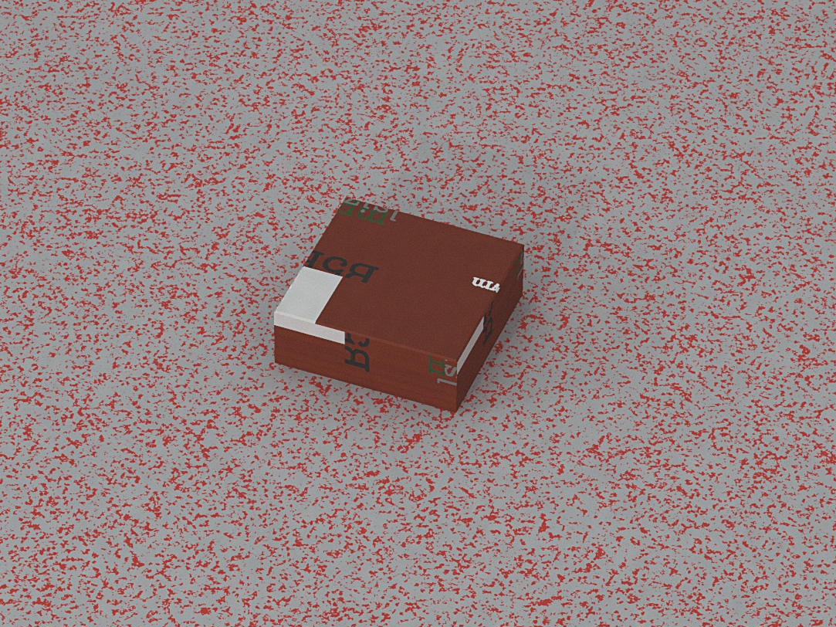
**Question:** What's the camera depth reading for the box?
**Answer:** 1.73 m

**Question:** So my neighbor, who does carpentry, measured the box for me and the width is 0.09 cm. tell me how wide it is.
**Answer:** About 0.09 m, going by the photo. Is 0.09 cm a typo?

